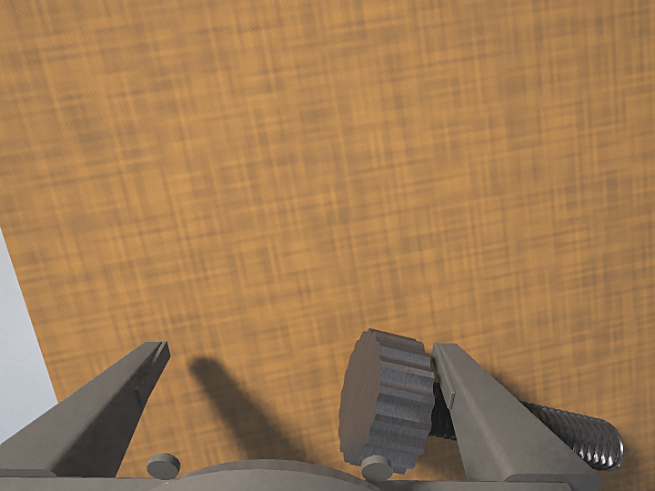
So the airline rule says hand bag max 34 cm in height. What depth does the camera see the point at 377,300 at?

approximately 13.2 cm

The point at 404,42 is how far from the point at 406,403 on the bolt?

approximately 10.6 cm

